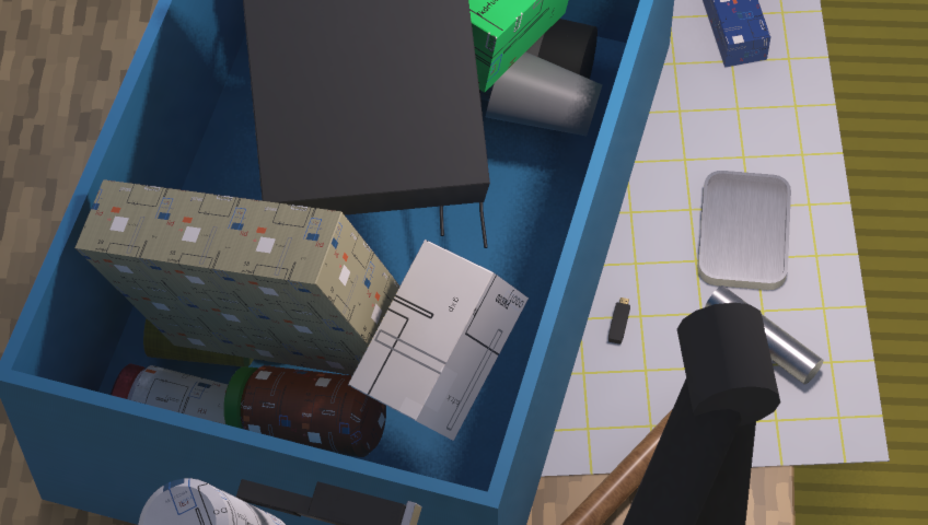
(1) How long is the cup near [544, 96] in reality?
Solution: 0.3 ft
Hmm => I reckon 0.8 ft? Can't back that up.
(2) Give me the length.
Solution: 0.3 ft
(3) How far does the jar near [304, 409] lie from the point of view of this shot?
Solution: 6 ft
